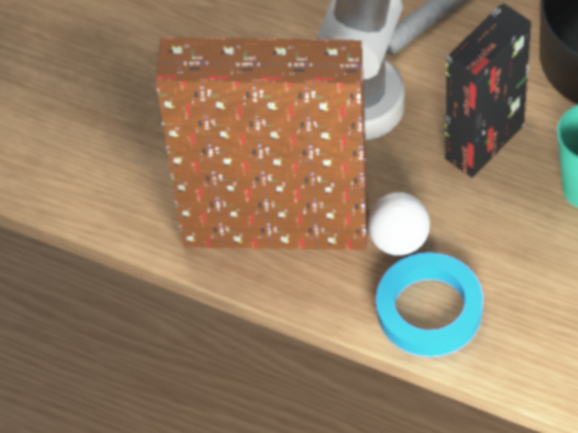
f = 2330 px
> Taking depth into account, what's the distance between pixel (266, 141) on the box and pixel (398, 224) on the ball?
0.2 meters
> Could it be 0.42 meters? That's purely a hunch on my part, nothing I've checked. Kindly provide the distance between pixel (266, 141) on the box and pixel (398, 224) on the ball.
0.2 meters
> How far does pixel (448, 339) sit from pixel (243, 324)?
1.1 meters
